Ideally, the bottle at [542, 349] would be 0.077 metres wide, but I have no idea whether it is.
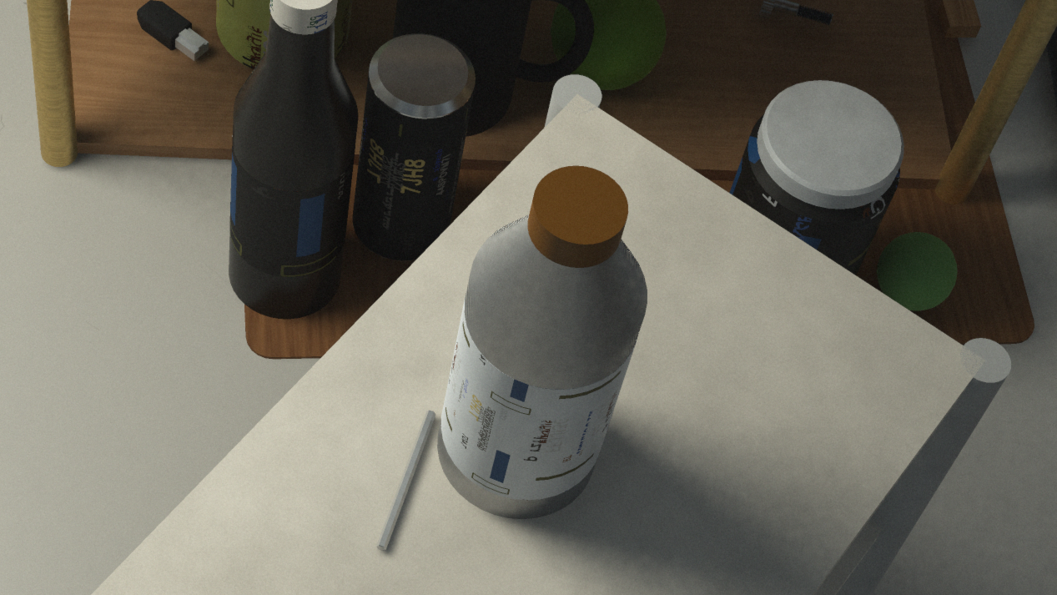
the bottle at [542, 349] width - 0.057 metres
